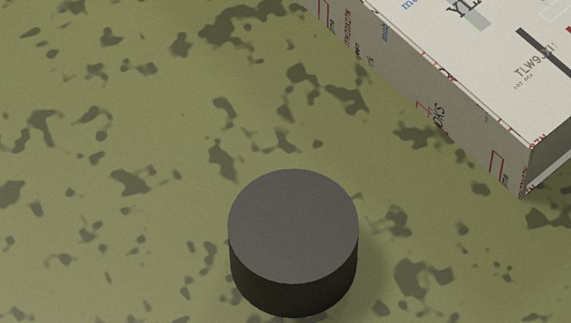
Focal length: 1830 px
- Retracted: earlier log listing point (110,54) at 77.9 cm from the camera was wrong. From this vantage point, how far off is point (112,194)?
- 56.7 cm
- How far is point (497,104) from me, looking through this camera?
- 54.7 cm
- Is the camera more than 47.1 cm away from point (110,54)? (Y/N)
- Y
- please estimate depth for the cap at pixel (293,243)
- 53.2 cm
